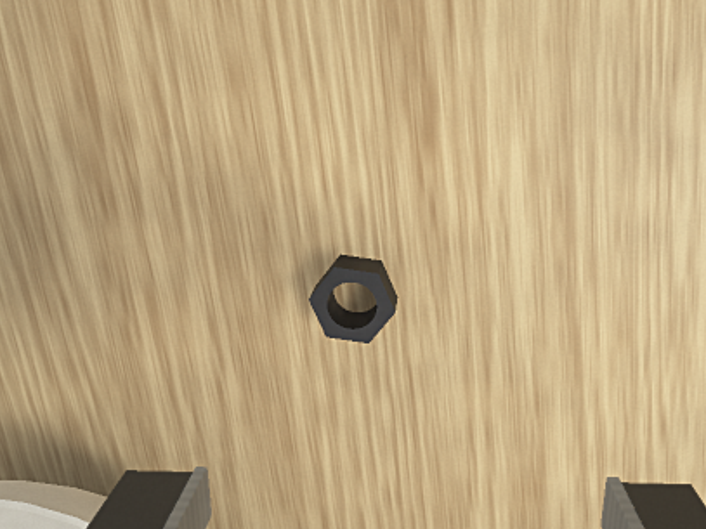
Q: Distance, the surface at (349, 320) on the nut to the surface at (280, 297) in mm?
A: ~28 millimetres.
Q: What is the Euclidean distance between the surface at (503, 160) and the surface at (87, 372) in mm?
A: ~176 millimetres.
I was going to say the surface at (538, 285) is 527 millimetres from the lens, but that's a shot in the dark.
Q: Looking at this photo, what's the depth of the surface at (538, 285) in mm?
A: ~197 millimetres.
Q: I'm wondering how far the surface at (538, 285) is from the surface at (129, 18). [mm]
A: ~164 millimetres.
